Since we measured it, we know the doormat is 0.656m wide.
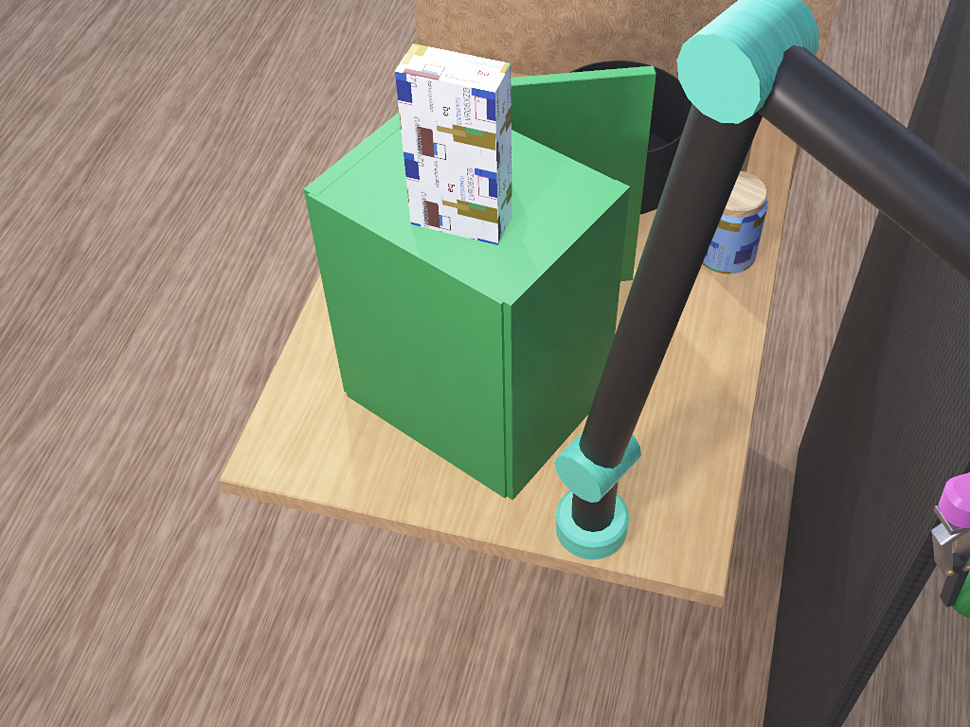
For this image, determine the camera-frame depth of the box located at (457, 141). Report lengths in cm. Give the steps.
Real size: about 9.8 cm
Opposite edges: (402, 144), (510, 143)
Size in pixels = sqrt((510 - 402)^2 + (144 - 143)^2) = 108 px
Focal length: about 1150 px
Distance from the camera = focal length * real size / size in pixels = 1150 * 9.8 / 108 = 104.4 cm
